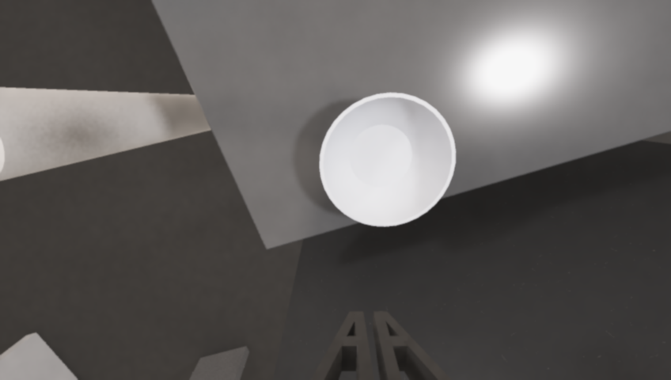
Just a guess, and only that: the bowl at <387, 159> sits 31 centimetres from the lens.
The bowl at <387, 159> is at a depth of 26 centimetres.
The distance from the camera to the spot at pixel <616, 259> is 25 centimetres.
